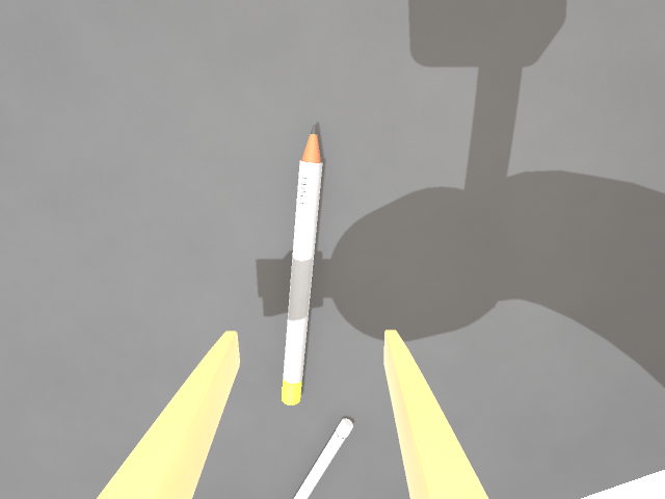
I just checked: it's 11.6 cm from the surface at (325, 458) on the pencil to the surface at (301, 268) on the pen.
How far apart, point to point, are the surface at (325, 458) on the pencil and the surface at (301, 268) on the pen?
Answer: 11.6 cm
